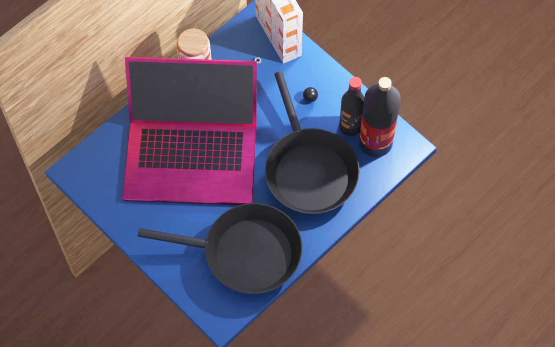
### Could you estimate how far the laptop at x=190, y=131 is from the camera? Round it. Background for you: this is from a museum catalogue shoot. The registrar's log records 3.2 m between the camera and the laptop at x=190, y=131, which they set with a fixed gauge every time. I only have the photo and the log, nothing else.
The depth is 3.2 m.

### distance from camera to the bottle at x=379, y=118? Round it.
That's 3 m.

